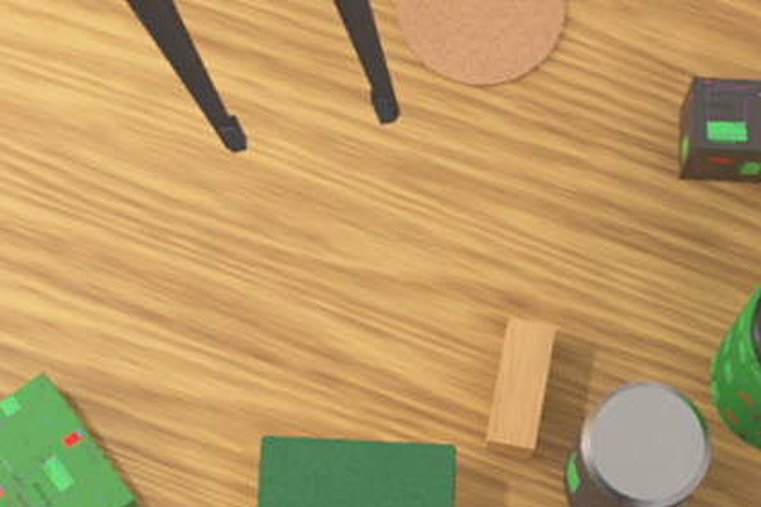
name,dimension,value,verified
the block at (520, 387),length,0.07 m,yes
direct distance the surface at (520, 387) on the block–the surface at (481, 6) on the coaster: 0.22 m
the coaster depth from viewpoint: 1.36 m
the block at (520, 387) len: 0.07 m
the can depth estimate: 1.18 m
